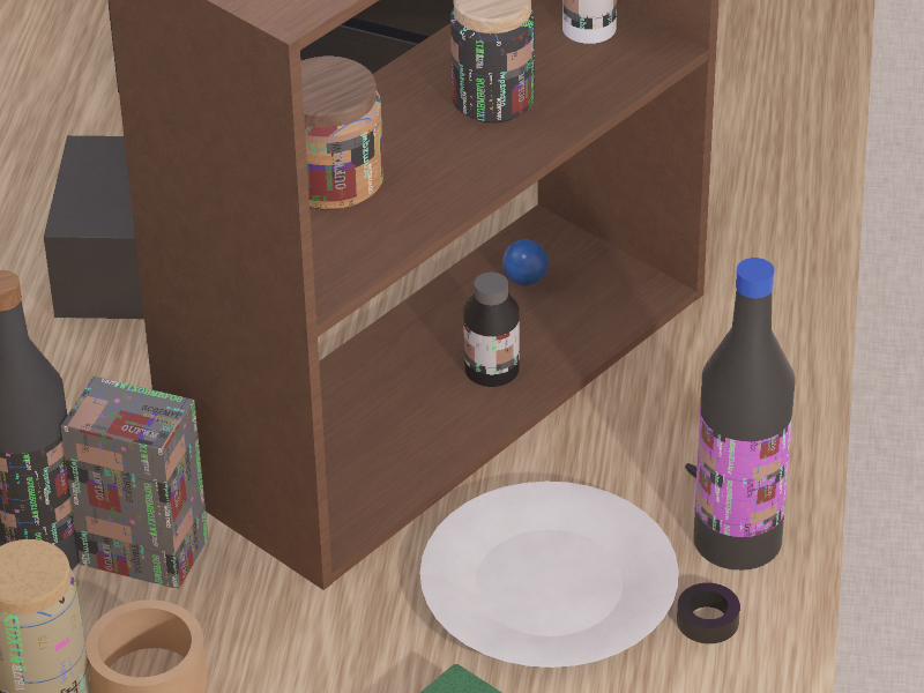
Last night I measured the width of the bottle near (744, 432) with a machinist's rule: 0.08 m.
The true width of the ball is 0.04 m.
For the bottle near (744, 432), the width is 0.08 m.
